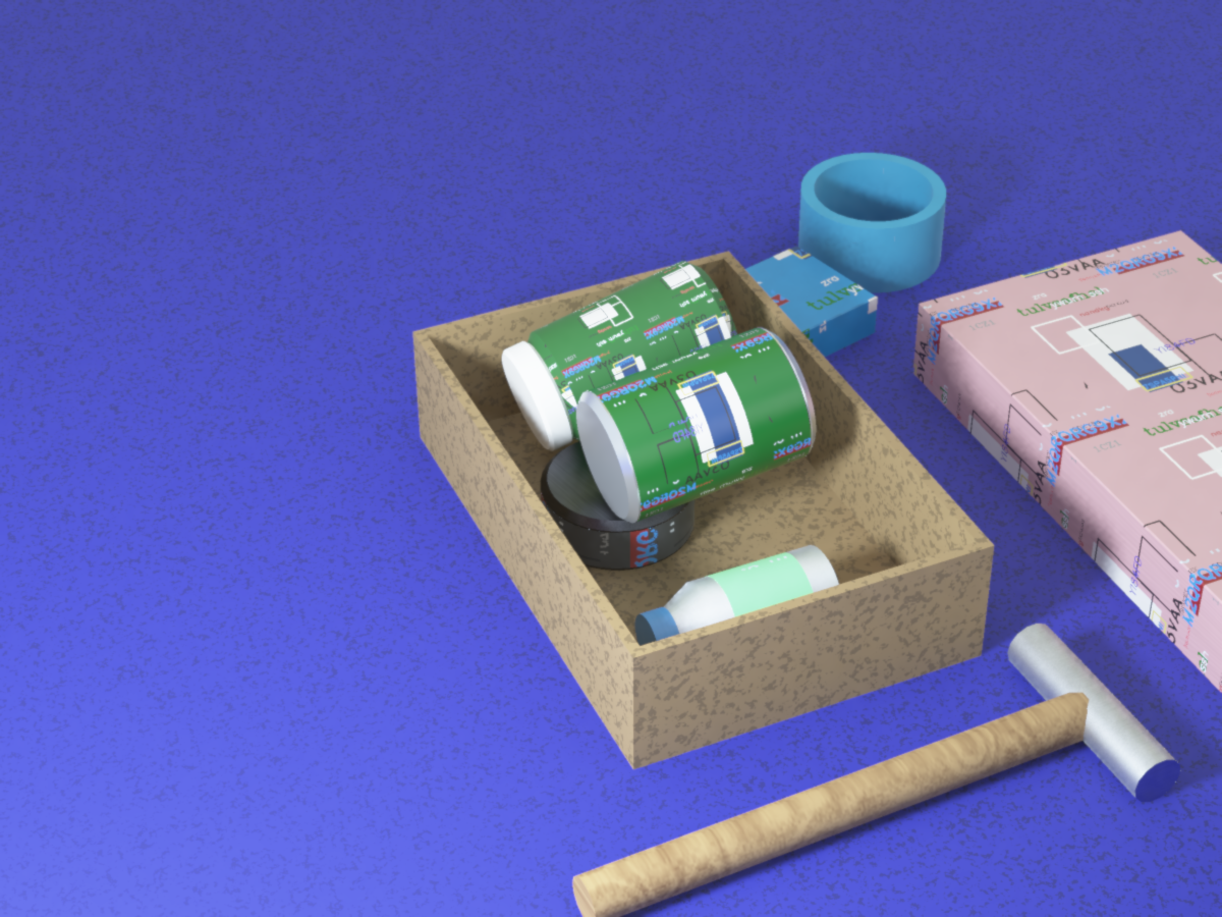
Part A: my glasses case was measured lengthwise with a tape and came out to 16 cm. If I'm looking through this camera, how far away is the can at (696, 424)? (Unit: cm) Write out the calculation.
Actual span ~ 12.4 cm
Opposite edges: (588, 465), (806, 383)
Span in pixels = sqrt((806 - 588)**2 + (465 - 383)**2) = 233 px
Focal length ~ 2400 px
Distance from the camera = focal length * actual span / span in pixels = 2400 * 12.4 / 233 = 127.7 cm
